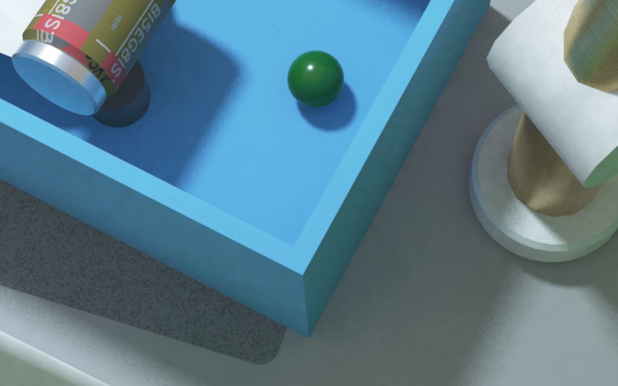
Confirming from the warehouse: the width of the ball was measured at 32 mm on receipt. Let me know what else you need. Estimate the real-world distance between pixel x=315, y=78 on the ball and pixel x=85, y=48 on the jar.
Approx. 136 mm
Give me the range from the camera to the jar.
Approx. 699 mm
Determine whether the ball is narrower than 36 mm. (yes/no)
Yes
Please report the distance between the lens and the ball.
Approx. 766 mm
